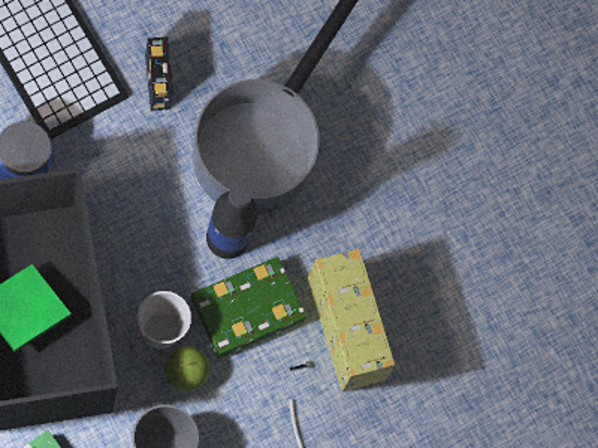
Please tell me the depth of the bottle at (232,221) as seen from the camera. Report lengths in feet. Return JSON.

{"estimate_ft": 12.7}

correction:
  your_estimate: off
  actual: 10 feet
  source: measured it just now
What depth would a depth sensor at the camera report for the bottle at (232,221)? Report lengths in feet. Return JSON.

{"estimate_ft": 10}

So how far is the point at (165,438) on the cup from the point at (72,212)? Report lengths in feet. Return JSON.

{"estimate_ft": 0.9}

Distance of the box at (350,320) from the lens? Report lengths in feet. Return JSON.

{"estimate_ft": 10.1}

